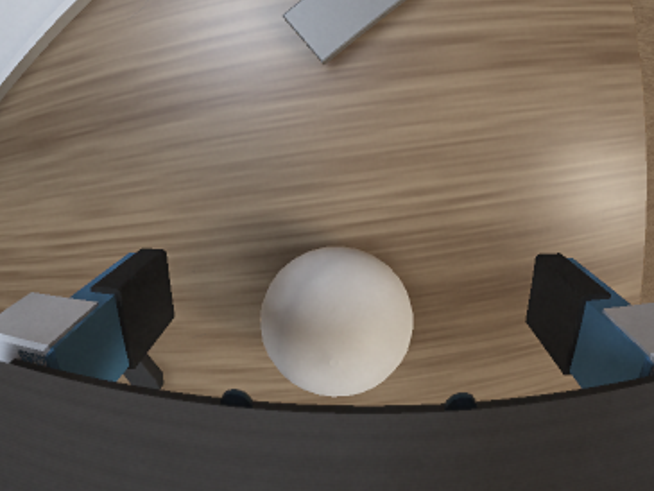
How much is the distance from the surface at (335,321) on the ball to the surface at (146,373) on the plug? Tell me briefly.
Looks like 140 millimeters.
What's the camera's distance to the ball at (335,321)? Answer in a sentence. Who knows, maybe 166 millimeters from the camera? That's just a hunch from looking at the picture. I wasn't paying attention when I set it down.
Its depth is about 161 millimeters.
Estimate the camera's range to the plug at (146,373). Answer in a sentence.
The camera is 236 millimeters from the plug at (146,373).
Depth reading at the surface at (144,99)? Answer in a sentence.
I'd say 199 millimeters.
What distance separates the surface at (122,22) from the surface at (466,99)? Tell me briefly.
Around 177 millimeters.
